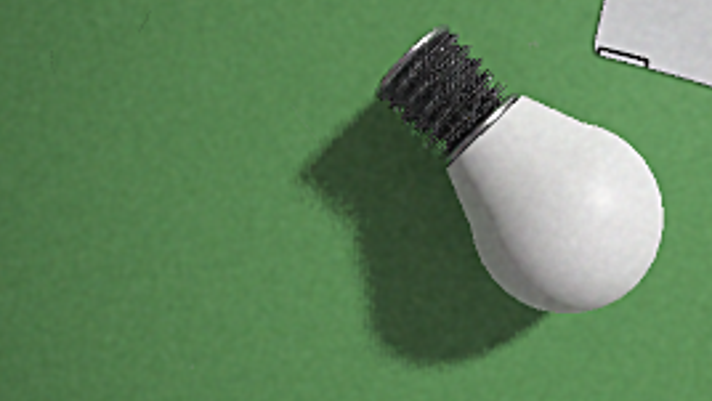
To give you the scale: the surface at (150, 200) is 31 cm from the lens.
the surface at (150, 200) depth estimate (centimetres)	31
